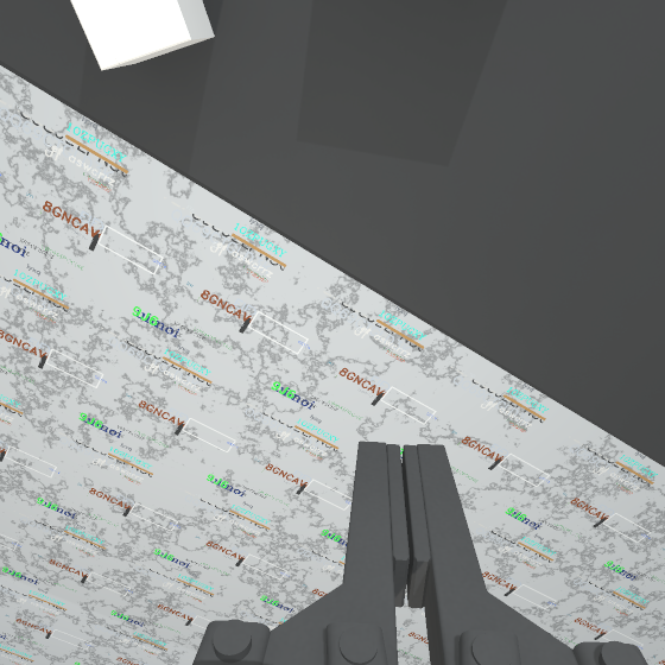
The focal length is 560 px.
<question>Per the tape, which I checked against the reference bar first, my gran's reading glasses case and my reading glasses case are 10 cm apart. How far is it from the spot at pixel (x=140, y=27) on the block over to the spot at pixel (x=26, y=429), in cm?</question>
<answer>~127 cm</answer>
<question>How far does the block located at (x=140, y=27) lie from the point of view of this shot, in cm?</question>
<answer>~13 cm</answer>
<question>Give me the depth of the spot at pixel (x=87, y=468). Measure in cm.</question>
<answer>~125 cm</answer>
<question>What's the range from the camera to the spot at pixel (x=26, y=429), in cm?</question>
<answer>~120 cm</answer>
